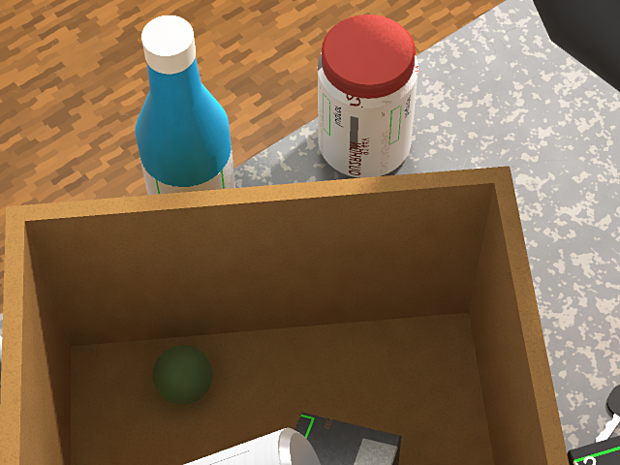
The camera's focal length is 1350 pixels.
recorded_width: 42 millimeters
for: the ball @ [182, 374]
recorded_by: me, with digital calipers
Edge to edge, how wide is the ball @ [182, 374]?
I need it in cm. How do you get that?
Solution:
Physical size = 4.2 cm (from the question)
Answer: 4.2 cm
